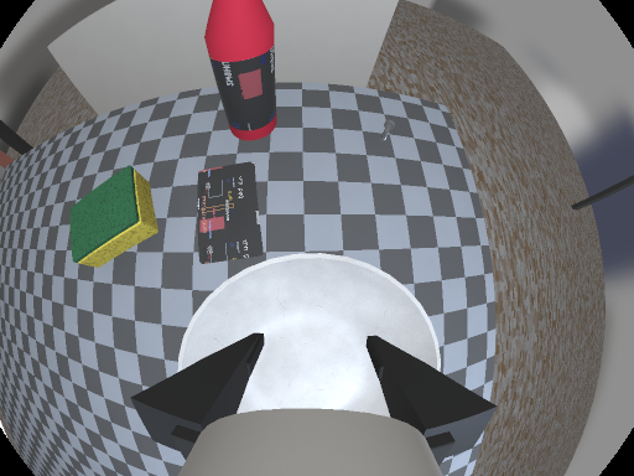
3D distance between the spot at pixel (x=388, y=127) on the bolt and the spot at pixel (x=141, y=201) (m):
0.24
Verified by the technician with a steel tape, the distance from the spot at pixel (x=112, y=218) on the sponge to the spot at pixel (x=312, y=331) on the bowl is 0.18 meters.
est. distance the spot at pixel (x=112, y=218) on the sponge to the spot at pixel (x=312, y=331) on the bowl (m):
0.18
